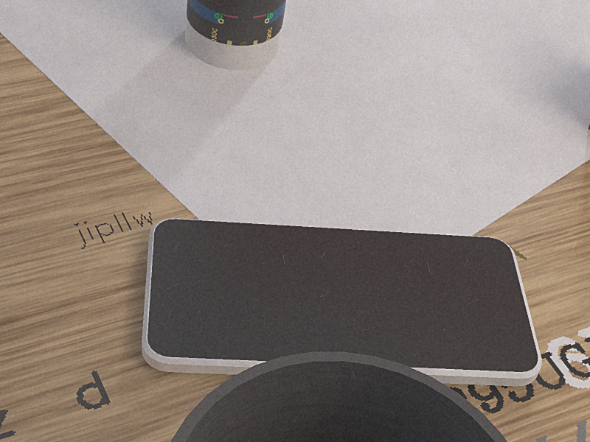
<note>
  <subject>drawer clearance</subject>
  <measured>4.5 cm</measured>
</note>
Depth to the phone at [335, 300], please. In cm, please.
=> 42.2
